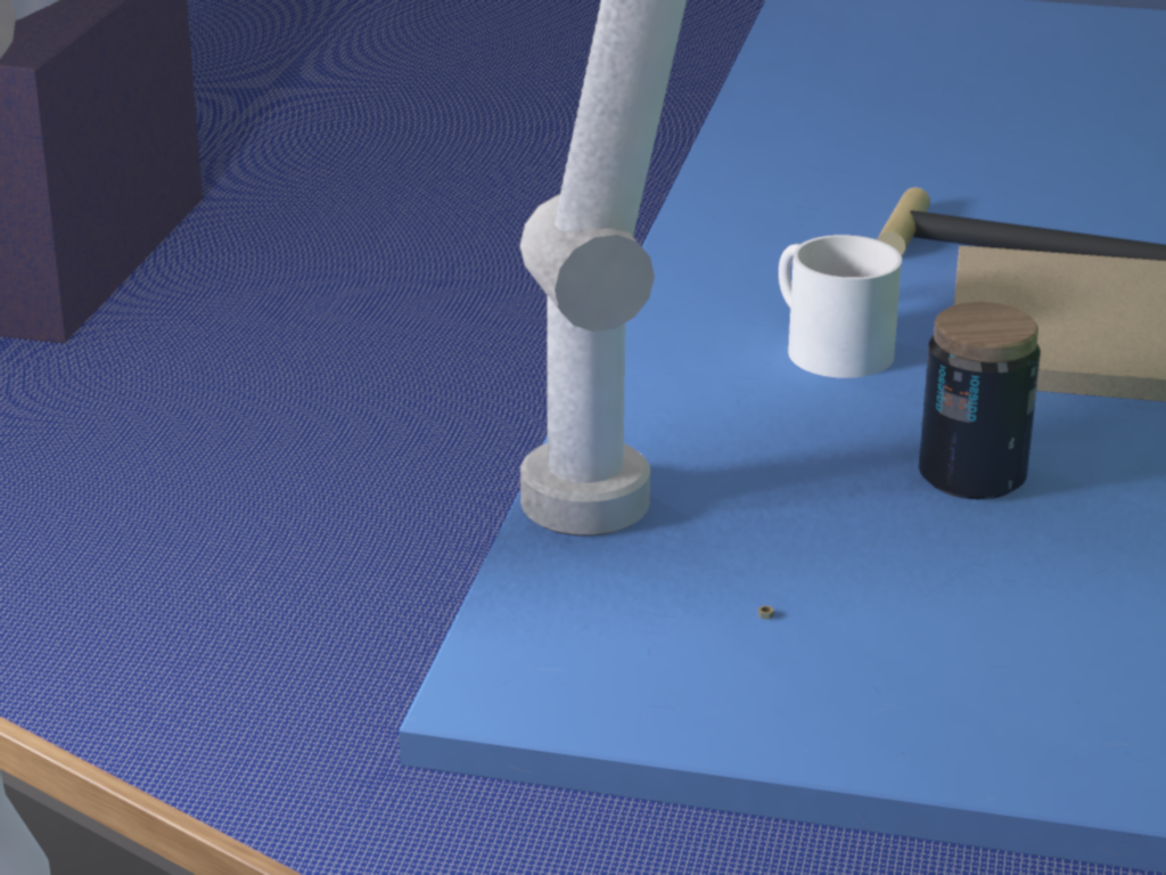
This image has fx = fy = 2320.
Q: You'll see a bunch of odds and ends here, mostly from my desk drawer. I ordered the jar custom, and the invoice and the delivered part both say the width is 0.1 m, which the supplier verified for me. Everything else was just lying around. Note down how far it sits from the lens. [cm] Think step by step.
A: Real size ~ 10.0 cm (from the question)
Edge pixels: (925, 396), (1034, 405)
Size in the image = sqrt((1034 - 925)**2 + (405 - 396)**2) = 109 px
Distance = focal length * real size / size in the image = 2320 * 10.0 / 109 = 212.8 cm
